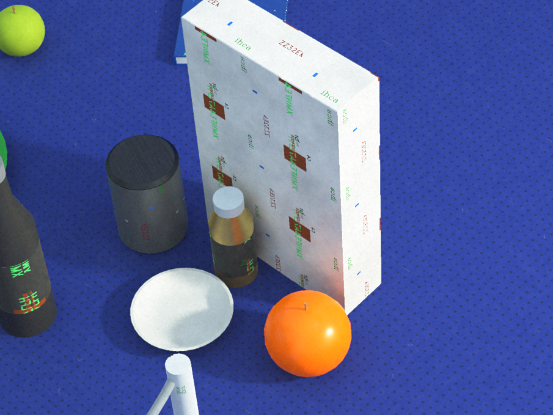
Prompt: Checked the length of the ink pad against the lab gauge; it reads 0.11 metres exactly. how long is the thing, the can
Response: 0.13 metres

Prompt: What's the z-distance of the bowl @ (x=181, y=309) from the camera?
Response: 1.74 metres

